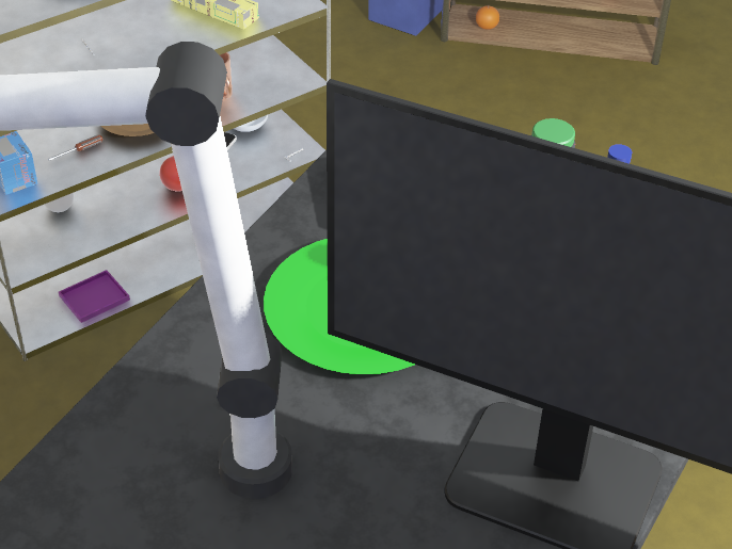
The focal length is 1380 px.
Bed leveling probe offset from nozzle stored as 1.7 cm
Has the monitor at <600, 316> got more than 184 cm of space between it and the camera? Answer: No.
